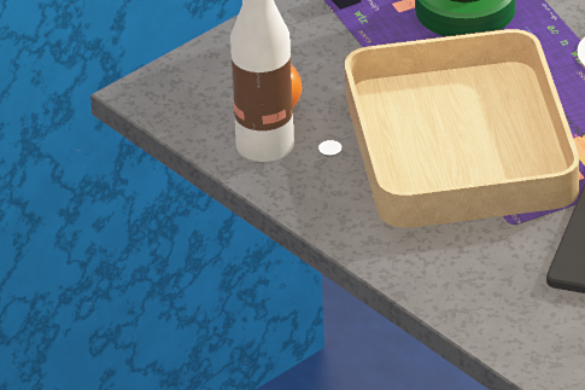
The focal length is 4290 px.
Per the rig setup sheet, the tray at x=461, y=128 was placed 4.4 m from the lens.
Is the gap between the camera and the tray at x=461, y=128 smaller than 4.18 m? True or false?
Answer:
False.
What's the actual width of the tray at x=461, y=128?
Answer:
0.22 m.
